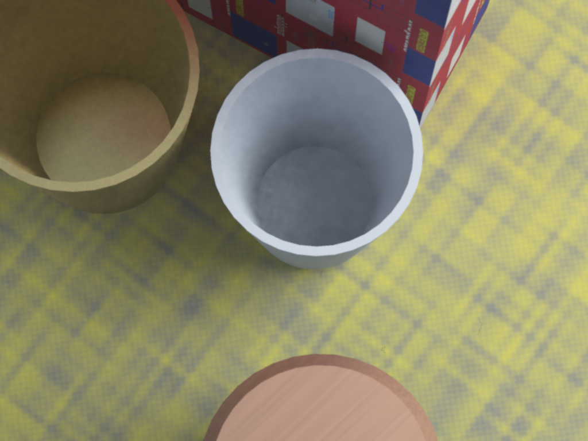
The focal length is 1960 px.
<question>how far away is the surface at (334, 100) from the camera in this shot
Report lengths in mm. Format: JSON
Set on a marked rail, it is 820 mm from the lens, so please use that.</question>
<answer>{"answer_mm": 820}</answer>
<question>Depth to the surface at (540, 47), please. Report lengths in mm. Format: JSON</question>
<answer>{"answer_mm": 890}</answer>
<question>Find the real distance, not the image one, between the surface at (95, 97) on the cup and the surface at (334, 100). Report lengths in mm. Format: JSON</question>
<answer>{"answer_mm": 123}</answer>
